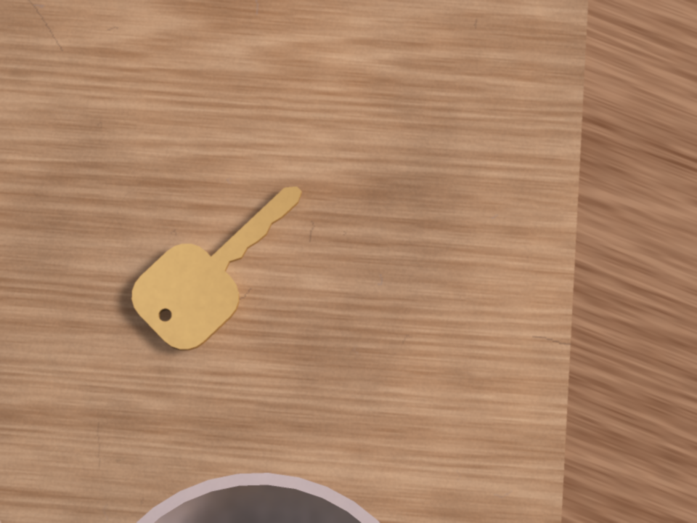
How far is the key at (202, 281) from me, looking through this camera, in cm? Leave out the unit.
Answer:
52.4
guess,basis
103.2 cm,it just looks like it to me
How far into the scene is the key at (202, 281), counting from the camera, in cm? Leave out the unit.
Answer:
52.4
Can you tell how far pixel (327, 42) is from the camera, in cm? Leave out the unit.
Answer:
54.1
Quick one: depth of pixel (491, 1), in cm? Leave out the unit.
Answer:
54.4
